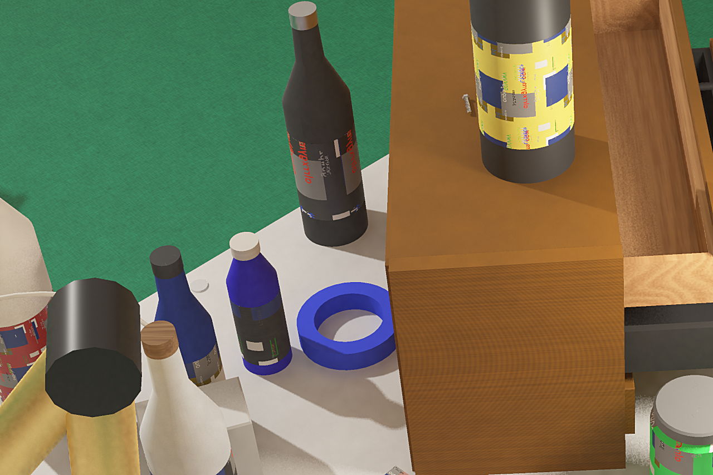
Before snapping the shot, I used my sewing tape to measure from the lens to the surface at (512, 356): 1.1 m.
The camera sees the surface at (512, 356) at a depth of 1.1 m.
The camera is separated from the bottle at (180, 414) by 1.03 m.
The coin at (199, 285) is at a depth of 1.36 m.
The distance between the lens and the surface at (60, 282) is 2.28 m.
